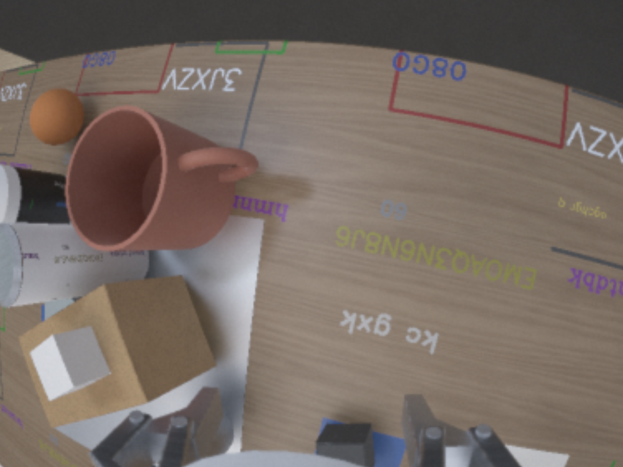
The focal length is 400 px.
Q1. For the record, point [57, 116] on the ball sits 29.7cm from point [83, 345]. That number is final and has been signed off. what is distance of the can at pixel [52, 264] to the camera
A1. roughly 28.7cm

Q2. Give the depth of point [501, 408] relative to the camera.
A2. roughly 31.5cm

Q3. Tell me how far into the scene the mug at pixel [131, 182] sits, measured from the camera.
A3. roughly 40.5cm

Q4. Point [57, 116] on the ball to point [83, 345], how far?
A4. 29.7cm

